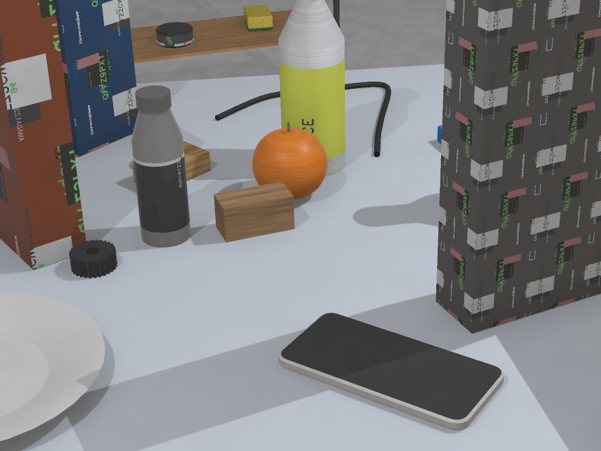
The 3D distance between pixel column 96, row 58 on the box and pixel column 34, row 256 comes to 27.3 cm.
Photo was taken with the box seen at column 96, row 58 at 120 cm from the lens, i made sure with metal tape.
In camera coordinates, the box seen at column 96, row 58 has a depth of 120 cm.
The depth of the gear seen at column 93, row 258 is 99.7 cm.
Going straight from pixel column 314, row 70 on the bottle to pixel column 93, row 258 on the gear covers 28.8 cm.
